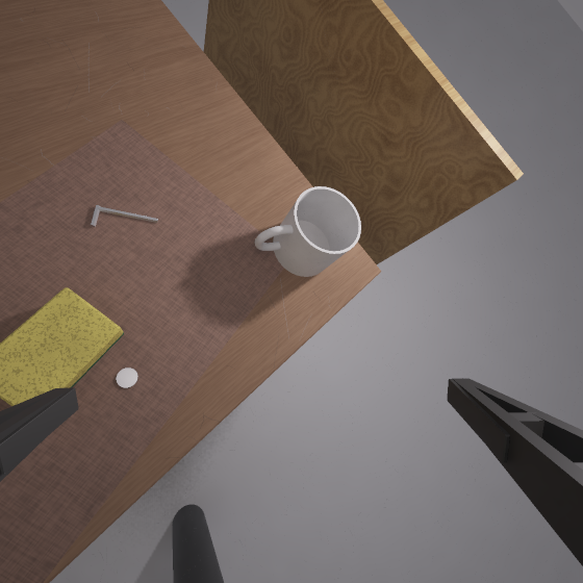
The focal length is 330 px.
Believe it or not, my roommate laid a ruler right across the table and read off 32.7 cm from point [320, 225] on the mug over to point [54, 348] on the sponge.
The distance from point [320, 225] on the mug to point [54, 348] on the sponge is 32.7 cm.
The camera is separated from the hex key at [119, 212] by 36.5 cm.
